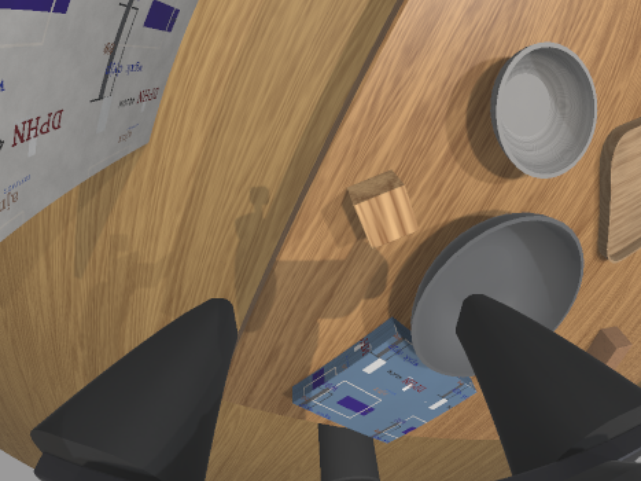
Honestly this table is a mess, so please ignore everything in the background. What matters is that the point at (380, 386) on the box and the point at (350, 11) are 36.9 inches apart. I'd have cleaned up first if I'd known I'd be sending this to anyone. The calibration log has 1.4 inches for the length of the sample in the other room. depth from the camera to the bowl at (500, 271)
11.3 inches
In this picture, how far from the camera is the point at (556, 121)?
8.5 inches
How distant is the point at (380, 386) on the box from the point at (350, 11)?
36.9 inches
